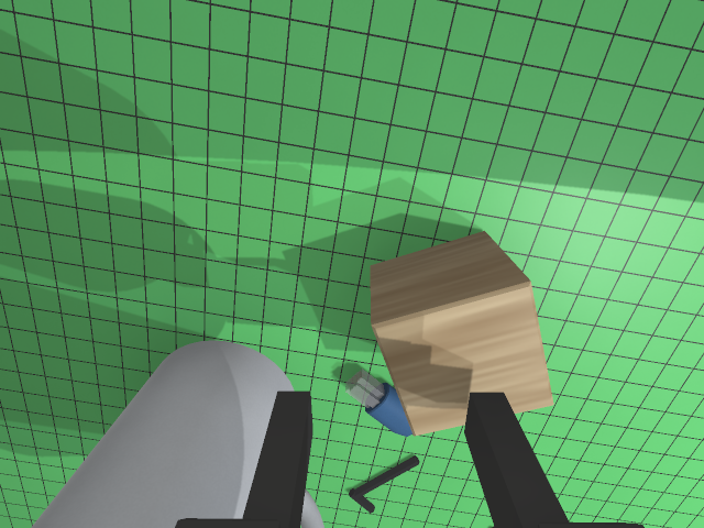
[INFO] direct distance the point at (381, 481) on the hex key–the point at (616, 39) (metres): 0.226
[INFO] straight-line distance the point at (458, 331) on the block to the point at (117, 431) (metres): 0.127
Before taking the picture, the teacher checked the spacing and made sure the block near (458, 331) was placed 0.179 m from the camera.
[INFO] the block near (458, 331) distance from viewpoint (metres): 0.179
